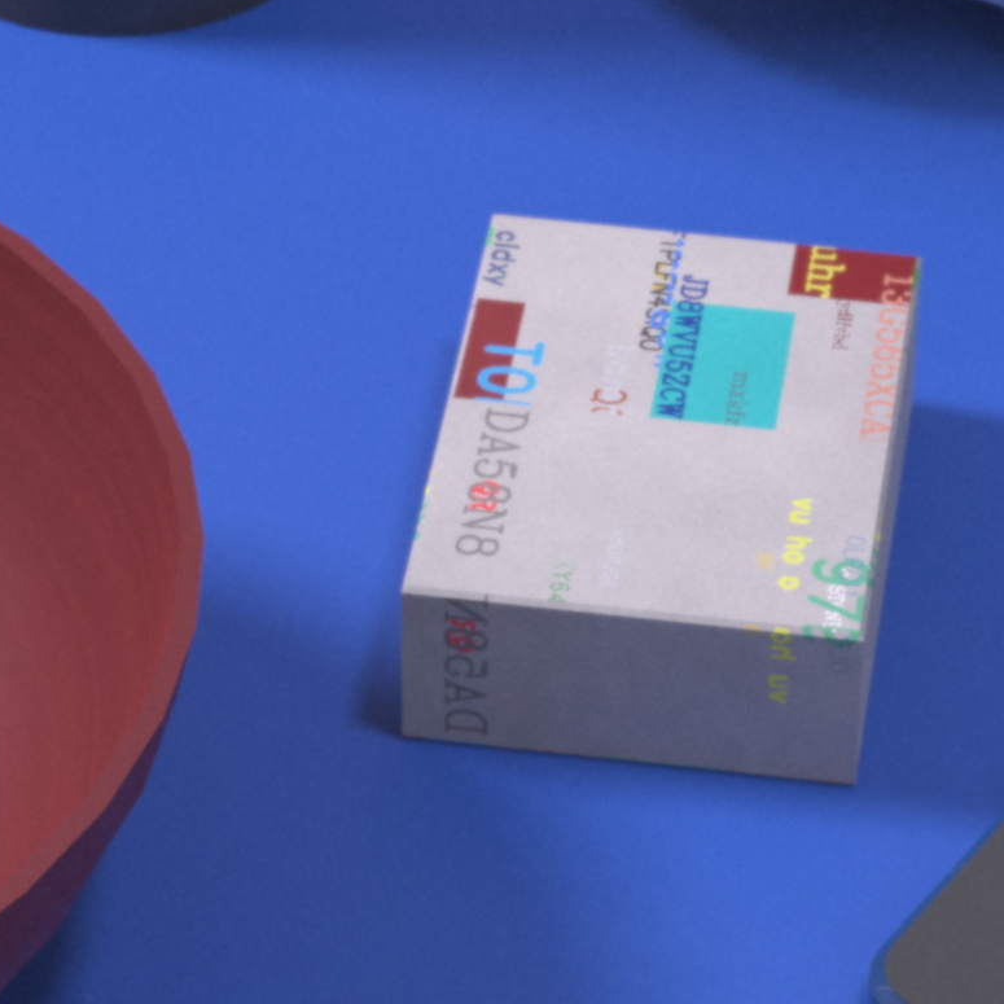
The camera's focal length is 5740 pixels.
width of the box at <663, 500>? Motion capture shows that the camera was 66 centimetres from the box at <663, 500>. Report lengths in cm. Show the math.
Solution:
Depth = 66.0 cm (from the question)
Edge pixels: (430, 471), (892, 521)
Size in the image = √((892 - 430)² + (521 - 471)²) = 465 px
Actual size = depth × size in the image / focal length = 66.0 × 465 / 5740 = 5.3 cm
